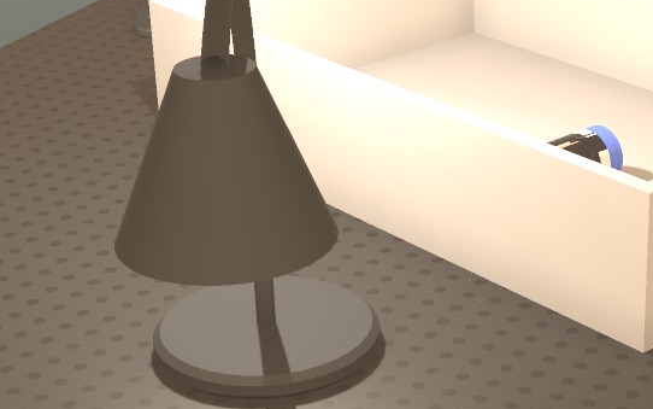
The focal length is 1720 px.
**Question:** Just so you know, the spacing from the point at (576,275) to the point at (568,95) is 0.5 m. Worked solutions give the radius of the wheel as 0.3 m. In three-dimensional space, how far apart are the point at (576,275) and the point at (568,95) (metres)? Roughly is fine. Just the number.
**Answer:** 0.5

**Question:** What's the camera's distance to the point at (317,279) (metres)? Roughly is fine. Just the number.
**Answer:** 1.4

